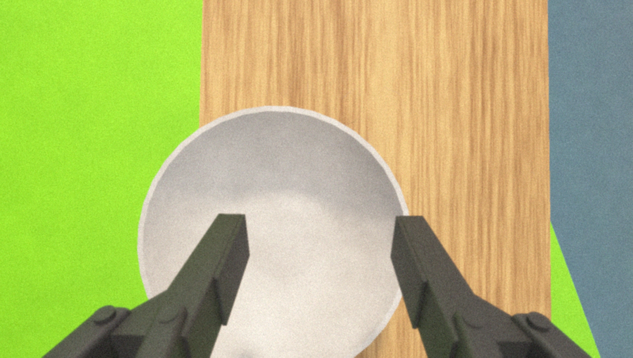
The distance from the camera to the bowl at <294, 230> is 209 millimetres.
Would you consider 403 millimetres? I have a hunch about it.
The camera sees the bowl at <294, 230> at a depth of 209 millimetres.
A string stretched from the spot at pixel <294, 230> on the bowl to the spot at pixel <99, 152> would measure 152 millimetres.
